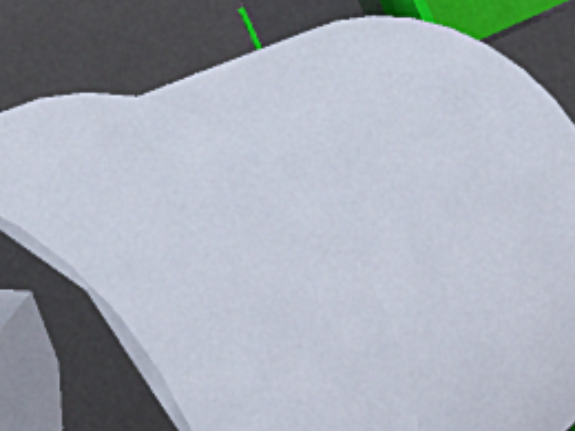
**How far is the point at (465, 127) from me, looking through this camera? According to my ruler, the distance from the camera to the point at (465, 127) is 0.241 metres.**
0.241 metres

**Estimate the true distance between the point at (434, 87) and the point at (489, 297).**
0.026 metres

